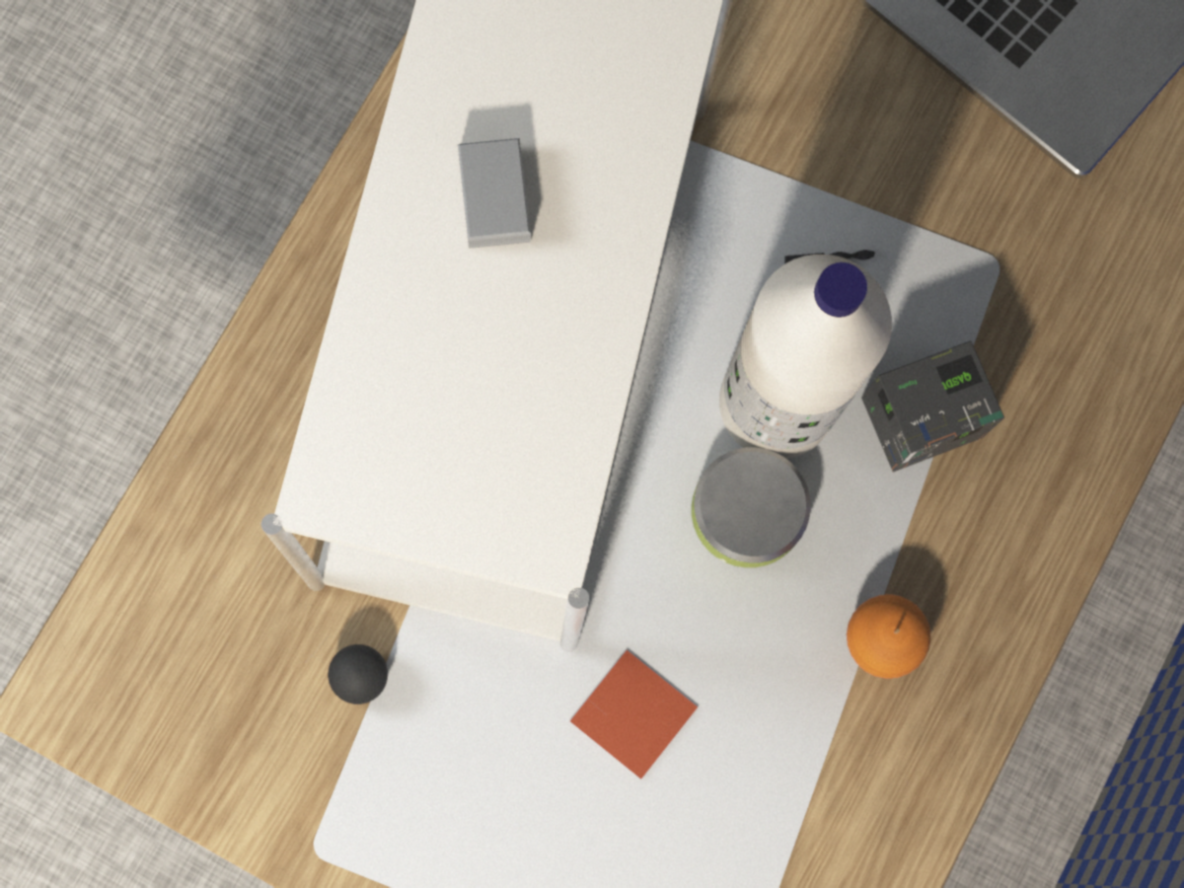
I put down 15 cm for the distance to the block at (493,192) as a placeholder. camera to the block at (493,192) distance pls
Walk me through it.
Physical size ~ 6.5 cm
Opposite edges: (488, 141), (500, 245)
Size in the image = sqrt((500 - 488)**2 + (245 - 141)**2) = 105 px
Focal length ~ 1990 px
Distance from the camera = focal length * physical size / size in the image = 1990 * 6.5 / 105 = 123.2 cm
